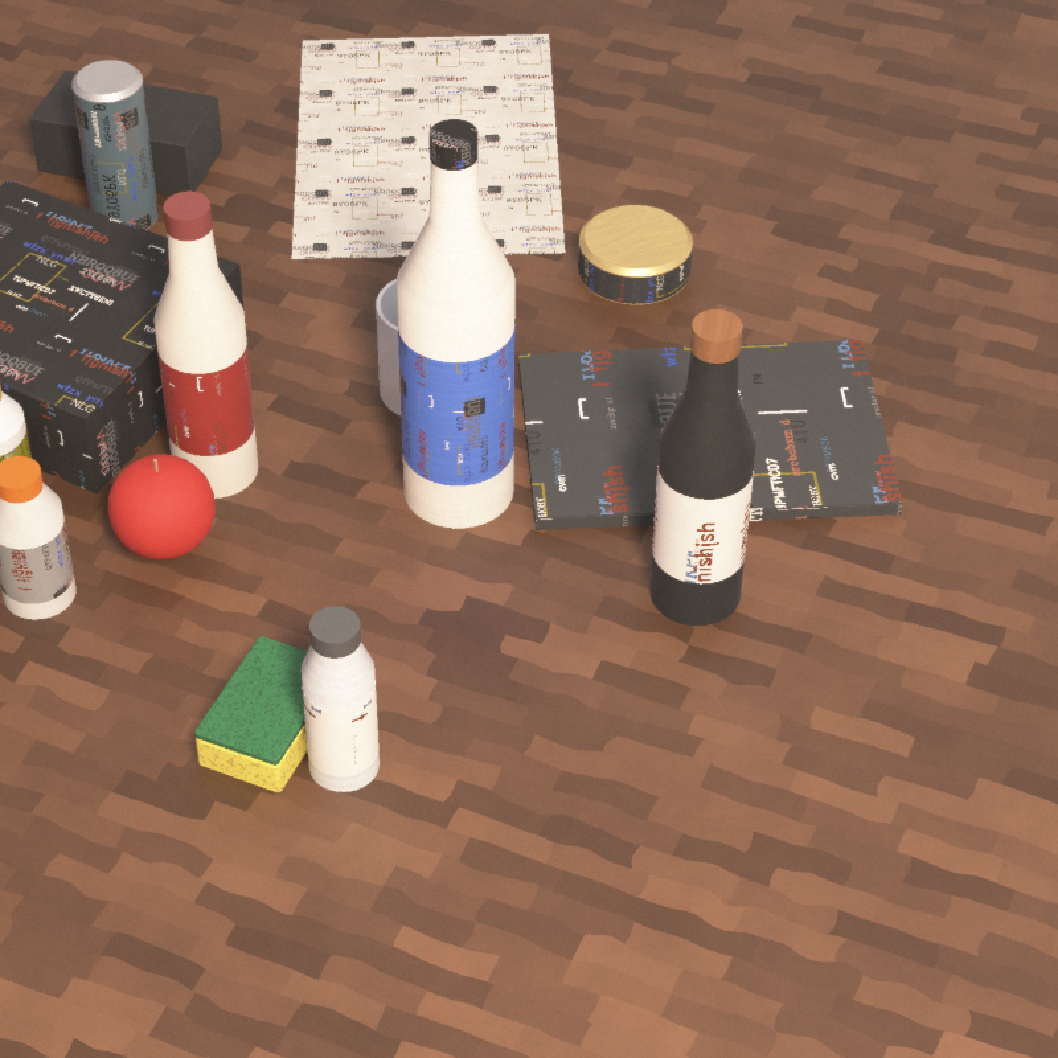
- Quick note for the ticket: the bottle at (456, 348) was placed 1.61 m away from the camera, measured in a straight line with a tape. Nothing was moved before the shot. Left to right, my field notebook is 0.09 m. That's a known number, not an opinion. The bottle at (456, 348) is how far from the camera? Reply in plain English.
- That's 1.61 m.
